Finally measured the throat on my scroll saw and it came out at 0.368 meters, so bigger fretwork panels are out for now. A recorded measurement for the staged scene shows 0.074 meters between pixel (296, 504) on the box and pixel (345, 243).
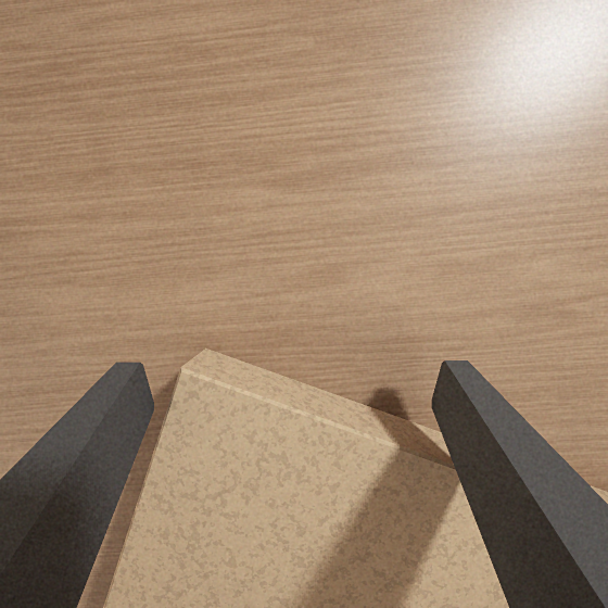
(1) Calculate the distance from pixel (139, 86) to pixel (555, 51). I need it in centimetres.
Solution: Around 12 centimetres.
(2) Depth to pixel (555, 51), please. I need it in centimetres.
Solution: Around 9.9 centimetres.
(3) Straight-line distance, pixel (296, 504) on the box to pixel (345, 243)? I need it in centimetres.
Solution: 7.4 centimetres.
